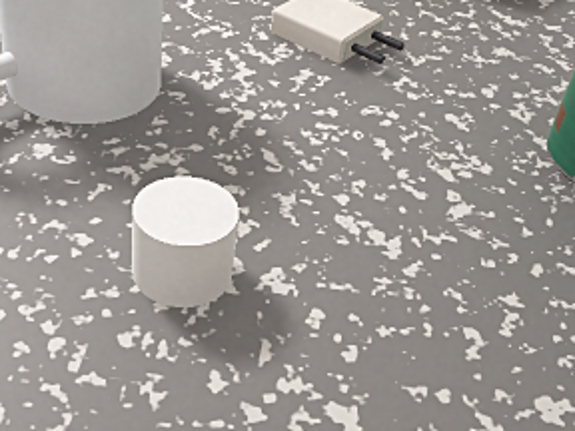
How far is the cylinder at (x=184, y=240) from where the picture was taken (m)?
approximately 0.265 m
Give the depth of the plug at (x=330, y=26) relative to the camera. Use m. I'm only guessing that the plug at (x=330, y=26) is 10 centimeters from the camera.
approximately 0.416 m
